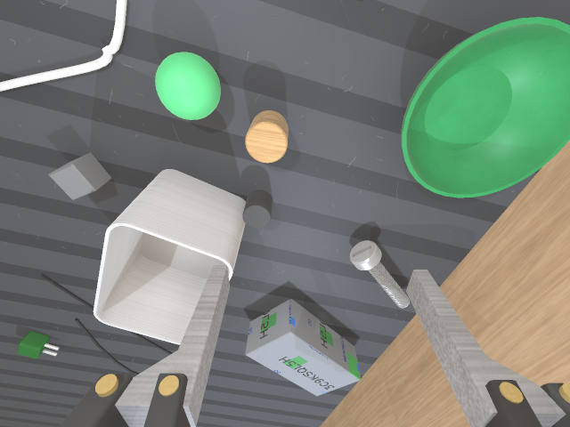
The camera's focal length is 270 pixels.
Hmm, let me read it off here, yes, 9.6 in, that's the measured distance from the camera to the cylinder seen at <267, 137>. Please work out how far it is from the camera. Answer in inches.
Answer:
9.6 in
